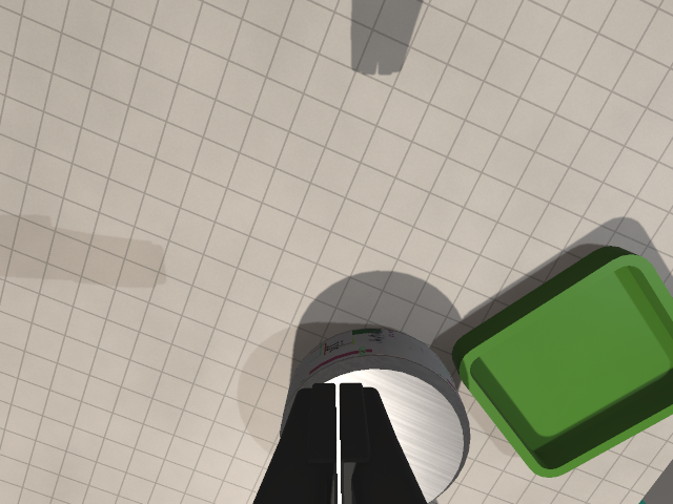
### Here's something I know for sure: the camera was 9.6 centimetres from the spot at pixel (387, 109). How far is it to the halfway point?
Going by the figure you gave, it's 4.8 centimetres.

